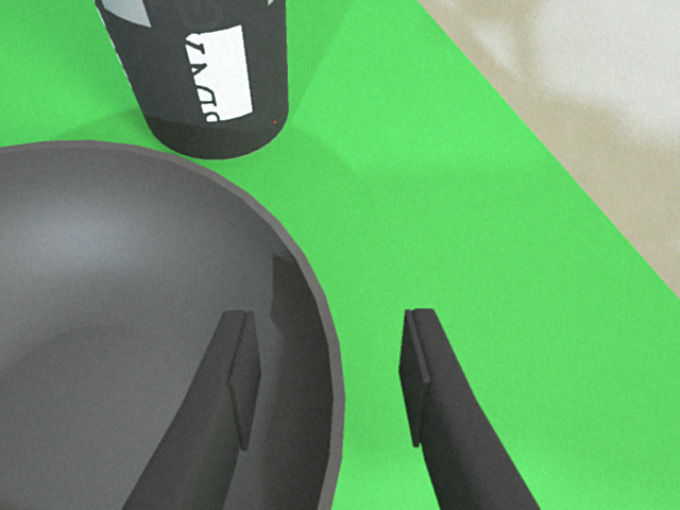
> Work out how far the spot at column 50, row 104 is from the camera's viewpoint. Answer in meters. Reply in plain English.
Maybe 0.195 m.
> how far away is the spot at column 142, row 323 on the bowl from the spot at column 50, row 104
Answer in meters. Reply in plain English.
Estimated: 0.125 m.
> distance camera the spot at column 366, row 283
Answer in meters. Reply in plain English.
The spot at column 366, row 283 sits about 0.167 m away.
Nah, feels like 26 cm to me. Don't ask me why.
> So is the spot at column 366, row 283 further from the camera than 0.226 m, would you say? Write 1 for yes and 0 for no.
0
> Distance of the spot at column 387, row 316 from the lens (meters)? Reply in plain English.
The depth is 0.161 m.
